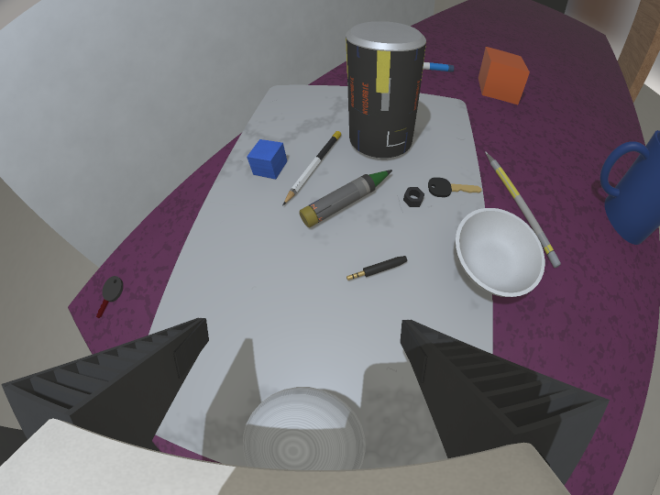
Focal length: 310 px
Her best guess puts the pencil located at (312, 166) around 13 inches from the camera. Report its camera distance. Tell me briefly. About 11 inches from the camera.
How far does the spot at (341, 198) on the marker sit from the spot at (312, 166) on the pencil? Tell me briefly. Estimated: 2 inches.
